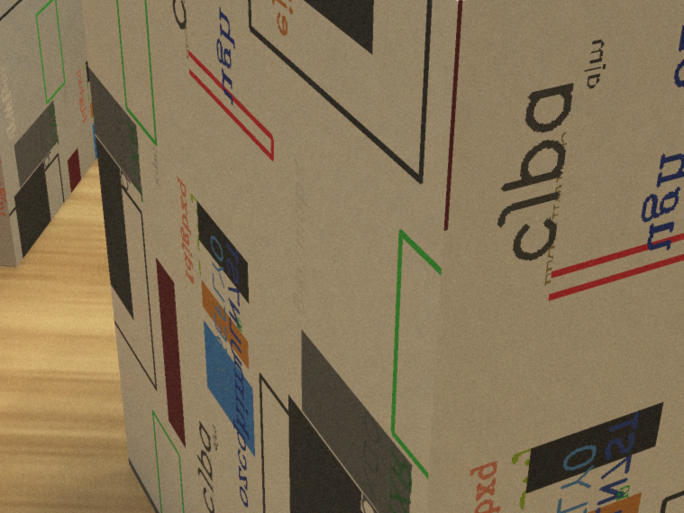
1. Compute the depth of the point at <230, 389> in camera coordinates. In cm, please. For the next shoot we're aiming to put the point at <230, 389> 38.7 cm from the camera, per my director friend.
27.7 cm
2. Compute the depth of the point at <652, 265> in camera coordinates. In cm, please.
19.5 cm
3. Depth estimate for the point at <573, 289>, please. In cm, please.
19 cm
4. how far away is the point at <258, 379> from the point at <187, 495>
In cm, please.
8.6 cm
